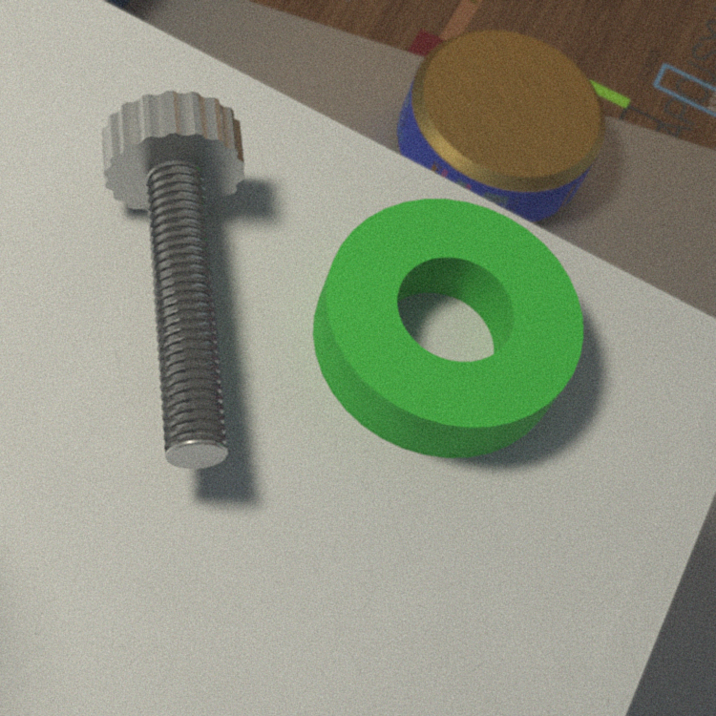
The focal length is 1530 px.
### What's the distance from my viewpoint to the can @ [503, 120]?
That's 64.4cm.

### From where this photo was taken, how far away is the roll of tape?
That's 39.4cm.

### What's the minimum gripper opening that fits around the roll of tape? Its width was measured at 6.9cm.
6.9cm

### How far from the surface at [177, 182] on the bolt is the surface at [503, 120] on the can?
Straight line: 28cm.

